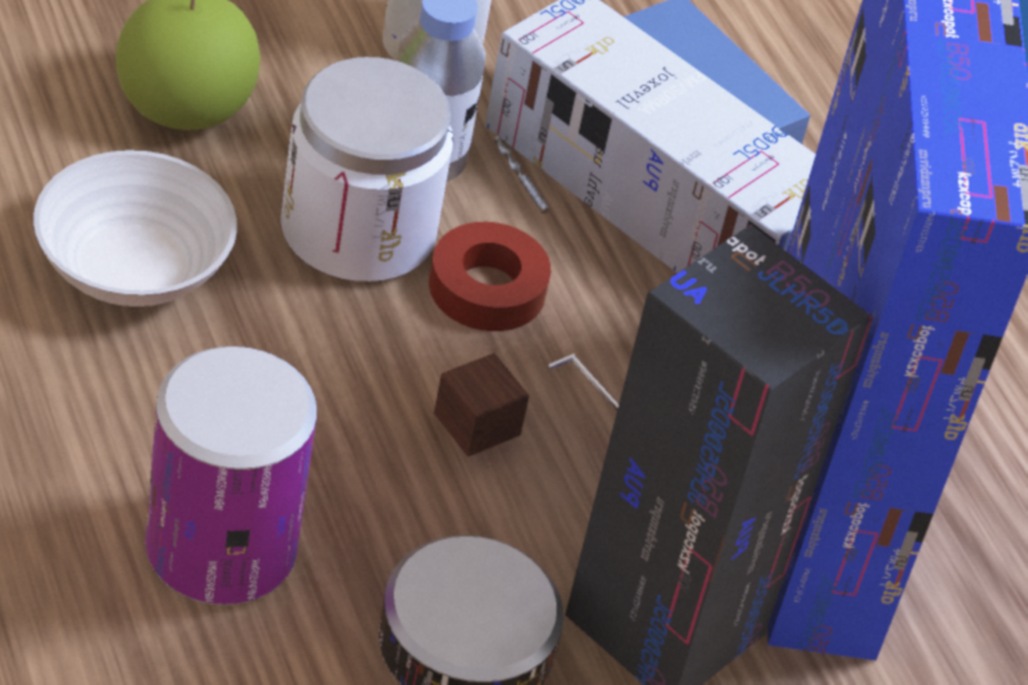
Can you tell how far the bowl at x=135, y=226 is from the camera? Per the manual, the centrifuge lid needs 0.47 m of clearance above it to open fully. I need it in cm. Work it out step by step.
Real size ≈ 10.6 cm
Endpoints: (35, 228), (236, 228)
Apparent size = 236 - 35 = 201 px
Focal length ≈ 2770 px
Distance from the camera = focal length * real size / apparent size = 2770 * 10.6 / 201 = 146.1 cm
